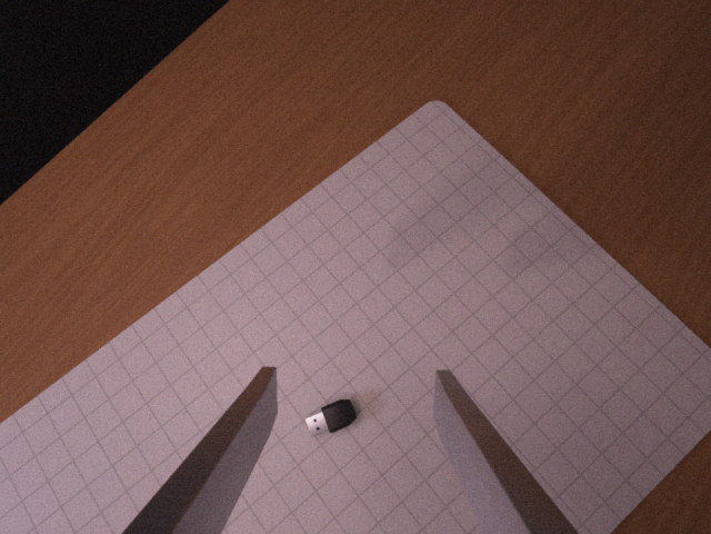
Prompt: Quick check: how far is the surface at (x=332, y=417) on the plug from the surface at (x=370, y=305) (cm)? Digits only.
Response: 7.9

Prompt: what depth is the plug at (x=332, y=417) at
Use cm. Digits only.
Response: 27.2

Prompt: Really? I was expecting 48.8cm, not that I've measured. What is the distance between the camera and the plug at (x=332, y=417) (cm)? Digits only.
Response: 27.2

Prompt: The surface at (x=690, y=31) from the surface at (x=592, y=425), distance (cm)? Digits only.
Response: 33.4

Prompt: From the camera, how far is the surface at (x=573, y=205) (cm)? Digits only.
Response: 31.8

